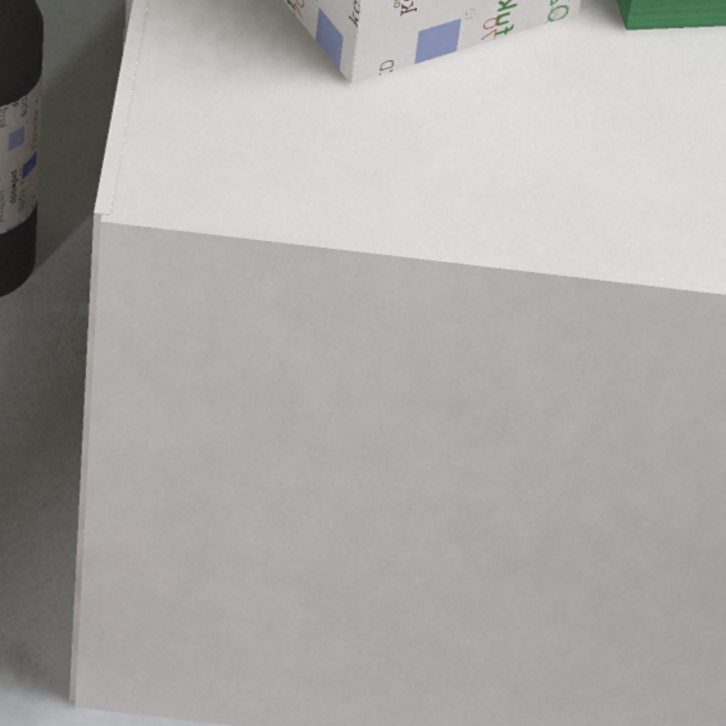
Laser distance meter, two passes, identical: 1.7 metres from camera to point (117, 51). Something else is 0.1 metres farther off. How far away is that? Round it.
1.8 metres
